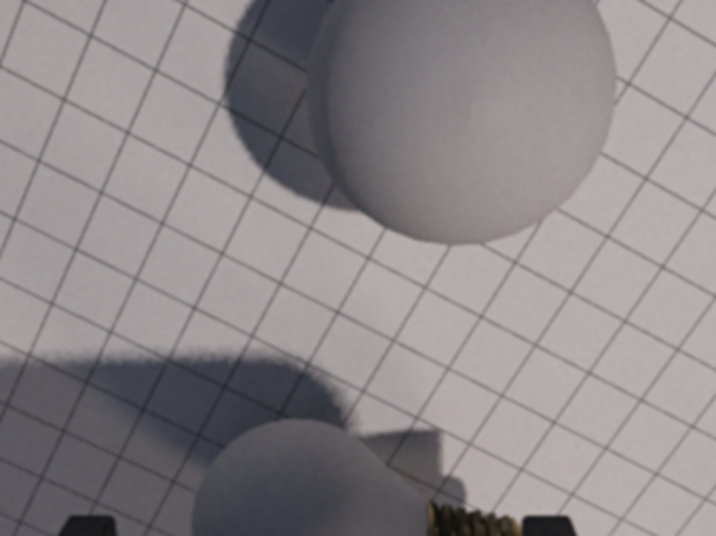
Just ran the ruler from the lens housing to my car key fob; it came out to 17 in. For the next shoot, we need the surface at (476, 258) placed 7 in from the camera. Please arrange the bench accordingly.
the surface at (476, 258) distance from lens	6 in
